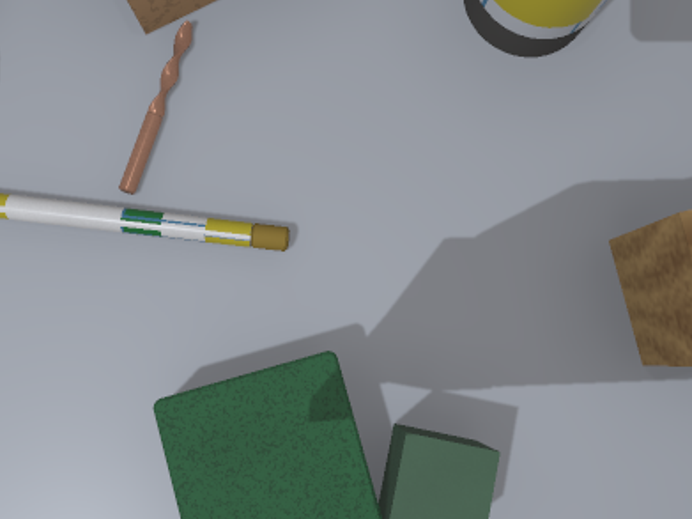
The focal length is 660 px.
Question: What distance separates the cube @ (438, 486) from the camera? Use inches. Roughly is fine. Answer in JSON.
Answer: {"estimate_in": 8}

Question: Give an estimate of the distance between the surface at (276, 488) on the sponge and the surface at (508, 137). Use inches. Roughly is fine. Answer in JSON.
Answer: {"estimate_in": 6}

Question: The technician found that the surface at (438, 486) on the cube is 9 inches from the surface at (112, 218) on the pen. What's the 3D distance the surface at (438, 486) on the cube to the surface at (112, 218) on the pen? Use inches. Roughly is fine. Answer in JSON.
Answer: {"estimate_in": 9}

